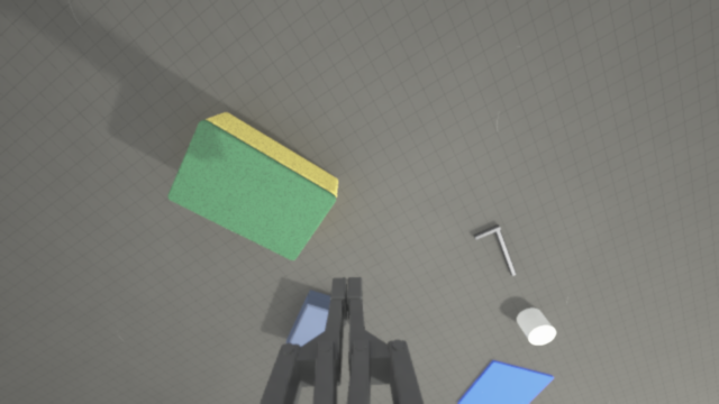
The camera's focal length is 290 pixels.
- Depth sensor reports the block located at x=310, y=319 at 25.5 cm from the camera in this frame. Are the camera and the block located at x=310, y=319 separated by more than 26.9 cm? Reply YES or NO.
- NO.
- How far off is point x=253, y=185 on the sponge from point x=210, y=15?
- About 10.6 cm.
